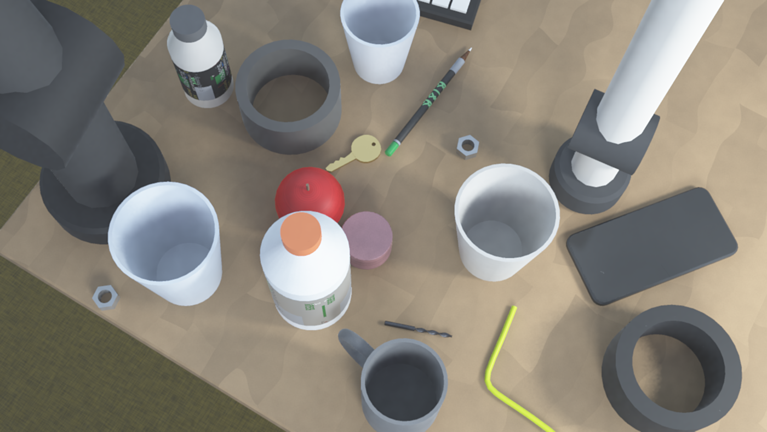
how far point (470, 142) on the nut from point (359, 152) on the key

105 mm

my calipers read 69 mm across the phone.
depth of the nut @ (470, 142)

844 mm

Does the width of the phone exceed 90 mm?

nope

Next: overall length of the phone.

143 mm

